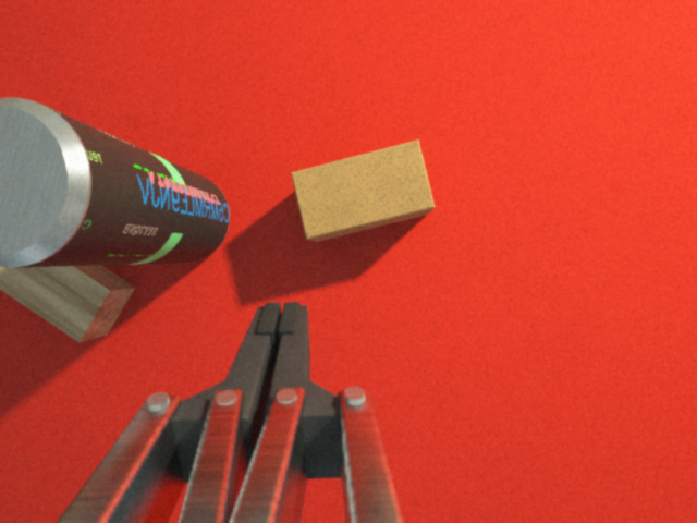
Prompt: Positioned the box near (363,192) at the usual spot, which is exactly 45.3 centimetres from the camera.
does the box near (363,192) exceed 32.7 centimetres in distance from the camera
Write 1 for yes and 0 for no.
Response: 1

